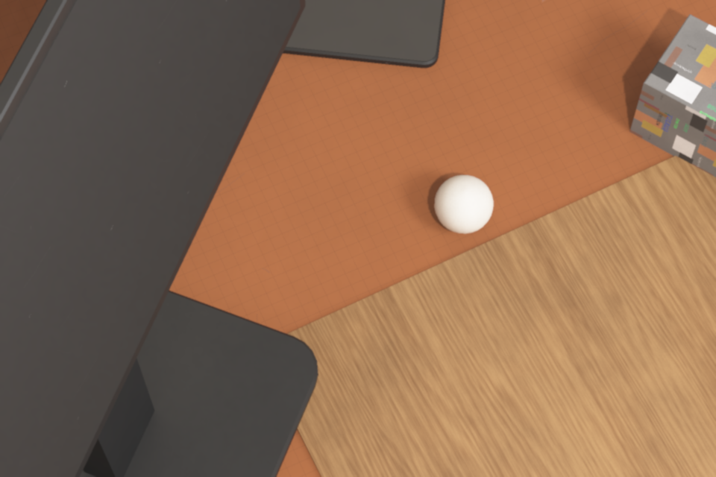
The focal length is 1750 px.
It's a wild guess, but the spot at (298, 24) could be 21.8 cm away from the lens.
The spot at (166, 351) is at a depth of 116.3 cm.
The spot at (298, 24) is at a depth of 127.4 cm.
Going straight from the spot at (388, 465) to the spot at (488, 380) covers 8.9 cm.
